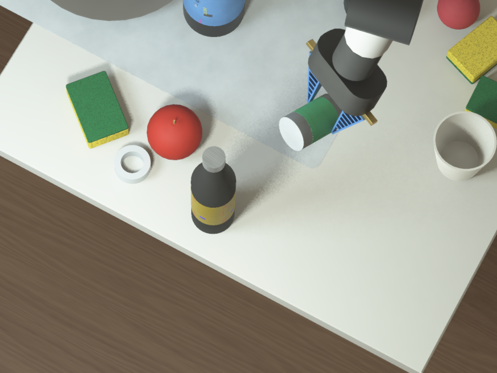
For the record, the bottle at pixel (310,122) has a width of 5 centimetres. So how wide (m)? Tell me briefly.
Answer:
Based on your figure, 0.05 metres.
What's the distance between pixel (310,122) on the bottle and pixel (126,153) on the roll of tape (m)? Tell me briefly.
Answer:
Straight line: 0.53 metres.
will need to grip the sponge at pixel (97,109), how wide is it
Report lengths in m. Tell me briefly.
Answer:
0.07 metres
